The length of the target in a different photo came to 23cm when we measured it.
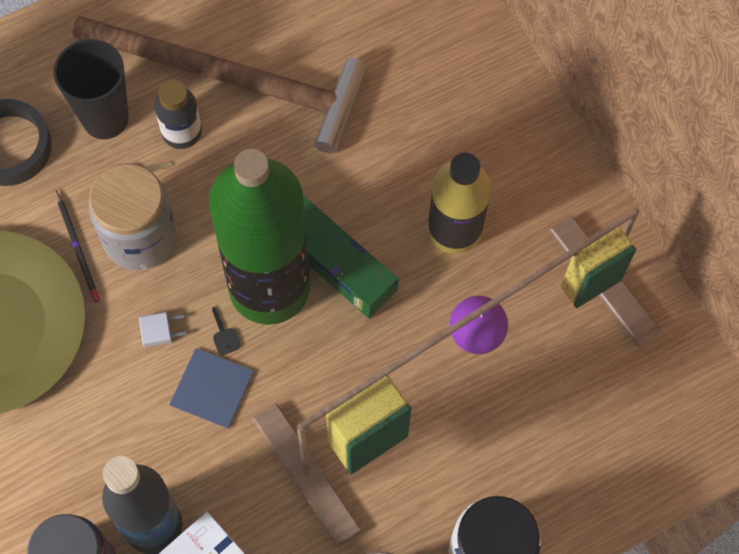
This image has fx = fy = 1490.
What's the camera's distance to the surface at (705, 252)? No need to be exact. The depth of the surface at (705, 252) is 153cm.
